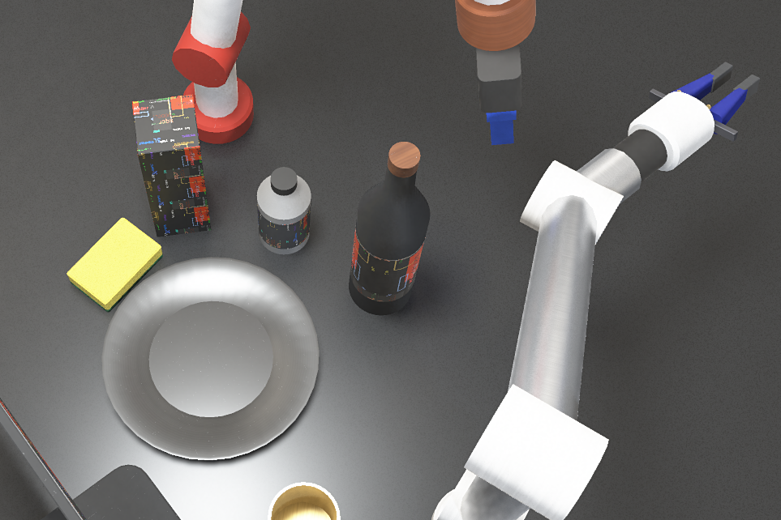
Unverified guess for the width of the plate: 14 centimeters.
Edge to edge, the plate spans 24.9 centimeters.
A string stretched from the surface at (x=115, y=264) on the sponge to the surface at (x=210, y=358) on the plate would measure 16.1 centimeters.
